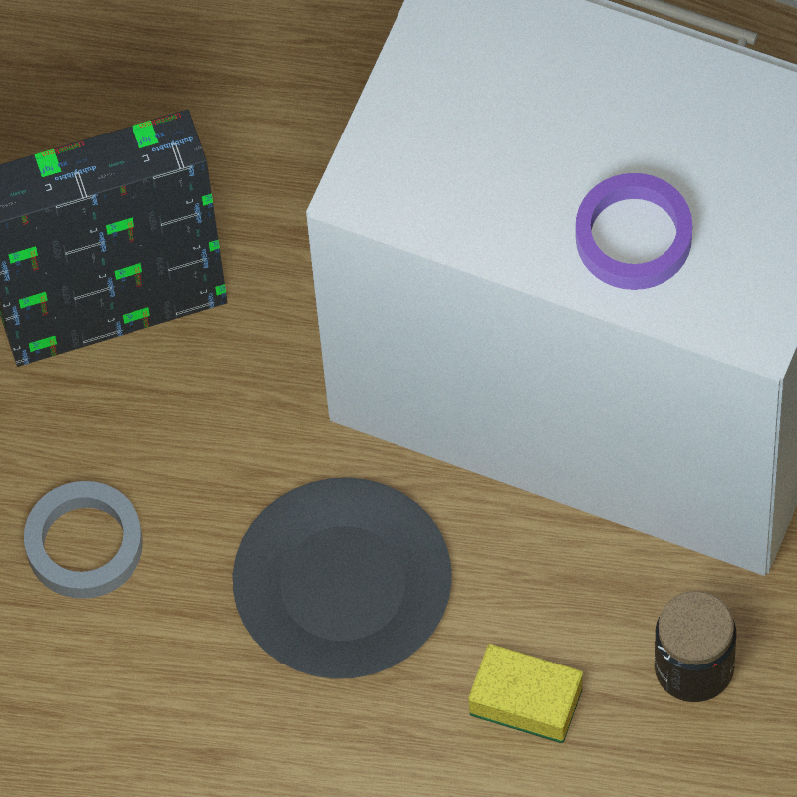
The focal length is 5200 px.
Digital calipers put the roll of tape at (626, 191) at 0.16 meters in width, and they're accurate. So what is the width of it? 0.16 meters
